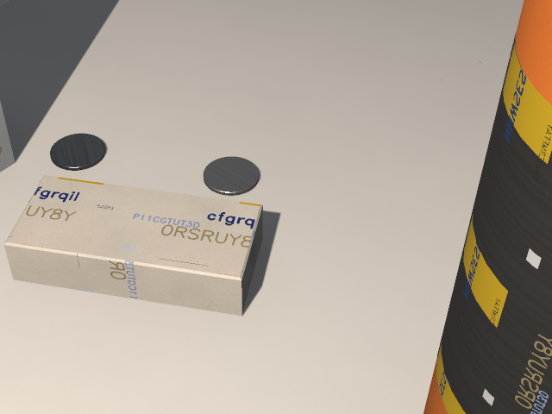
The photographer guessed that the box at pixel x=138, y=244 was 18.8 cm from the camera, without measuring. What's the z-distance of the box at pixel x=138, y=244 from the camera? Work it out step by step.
Actual size ~ 4.5 cm
Edge pixels: (124, 297), (141, 188)
Apparent size = sqrt((141 - 124)**2 + (297 - 188)**2) = 110 px
Focal length ~ 850 px
Depth = focal length * actual size / apparent size = 850 * 4.5 / 110 = 34.8 cm
